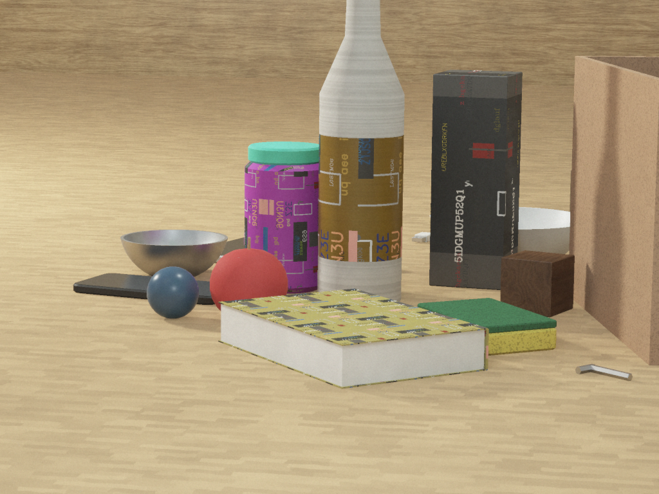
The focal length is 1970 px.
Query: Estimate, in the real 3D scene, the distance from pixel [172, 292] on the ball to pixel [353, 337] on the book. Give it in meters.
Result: 0.26 m
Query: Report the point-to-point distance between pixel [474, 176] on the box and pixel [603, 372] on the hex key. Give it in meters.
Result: 0.39 m
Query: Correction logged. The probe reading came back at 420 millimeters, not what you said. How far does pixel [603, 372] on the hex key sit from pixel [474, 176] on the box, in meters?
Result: 0.42 m
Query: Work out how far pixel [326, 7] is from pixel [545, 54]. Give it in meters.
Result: 0.55 m
